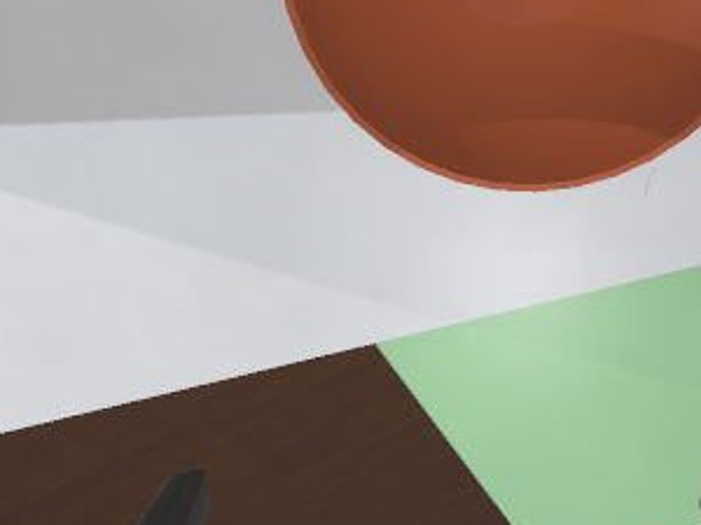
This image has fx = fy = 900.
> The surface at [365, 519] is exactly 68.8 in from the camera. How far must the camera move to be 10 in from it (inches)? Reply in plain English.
Going by the figure you gave, it's 58.8 in.
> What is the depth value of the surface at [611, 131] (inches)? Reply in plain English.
The depth is 13.2 in.
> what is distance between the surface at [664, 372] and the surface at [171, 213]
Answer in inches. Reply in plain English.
Straight line: 9.6 in.
